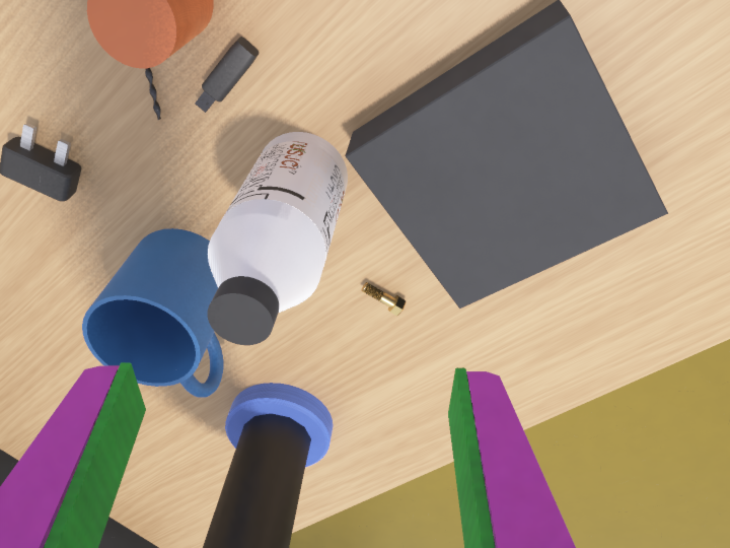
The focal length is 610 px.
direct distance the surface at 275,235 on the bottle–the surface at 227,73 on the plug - 4.6 inches
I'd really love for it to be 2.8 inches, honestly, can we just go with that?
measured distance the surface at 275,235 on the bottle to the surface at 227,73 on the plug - 4.6 inches
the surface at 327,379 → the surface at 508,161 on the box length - 9.6 inches
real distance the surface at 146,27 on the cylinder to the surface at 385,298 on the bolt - 9 inches
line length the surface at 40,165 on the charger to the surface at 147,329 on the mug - 5.1 inches
